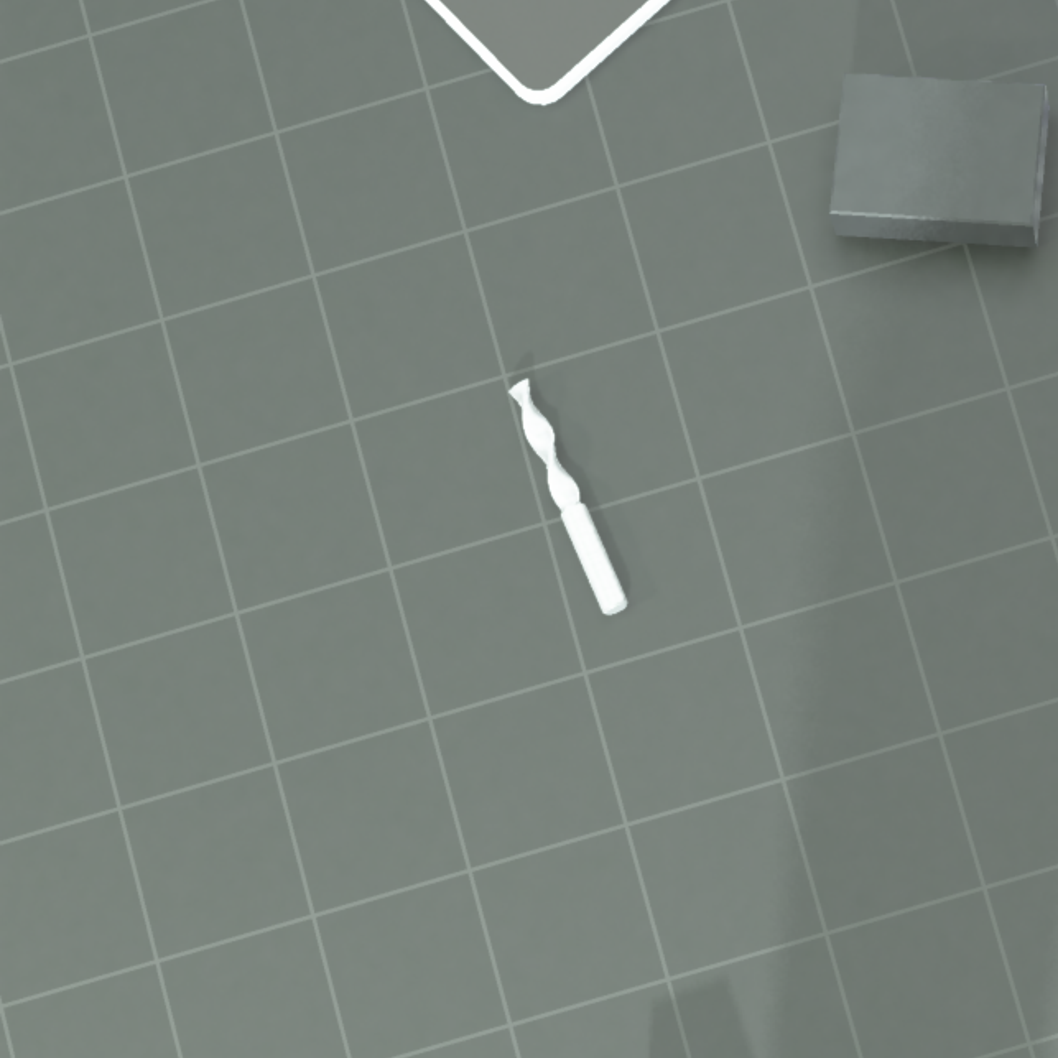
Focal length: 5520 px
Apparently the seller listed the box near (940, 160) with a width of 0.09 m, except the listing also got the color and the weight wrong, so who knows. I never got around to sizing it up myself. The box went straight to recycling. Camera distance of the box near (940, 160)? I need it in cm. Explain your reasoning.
True size ~ 6.5 cm
Edges: (836, 153), (1043, 166)
Apparent size = sqrt((1043 - 836)**2 + (166 - 153)**2) = 207 px
Distance from the camera = focal length * true size / apparent size = 5520 * 6.5 / 207 = 173.3 cm
